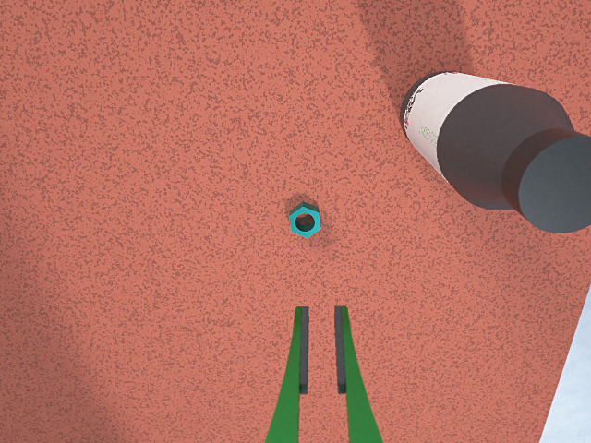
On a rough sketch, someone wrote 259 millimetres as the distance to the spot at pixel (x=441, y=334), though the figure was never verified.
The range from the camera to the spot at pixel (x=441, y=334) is 320 millimetres.
